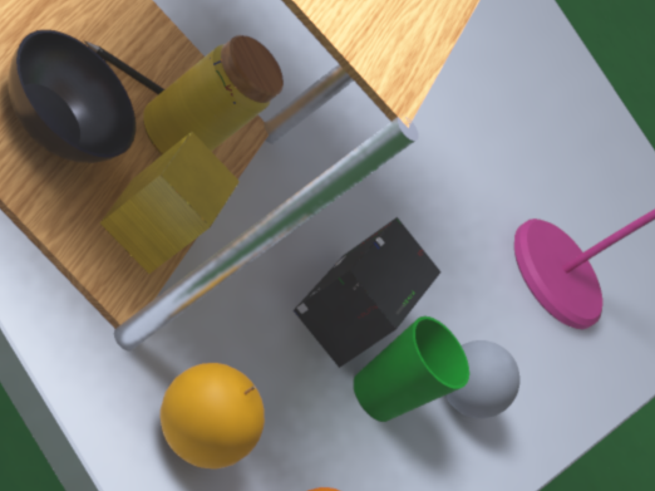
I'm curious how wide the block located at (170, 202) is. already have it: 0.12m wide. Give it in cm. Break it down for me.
Real span ≈ 12.0 cm (from the question)
Answer: 12.0 cm
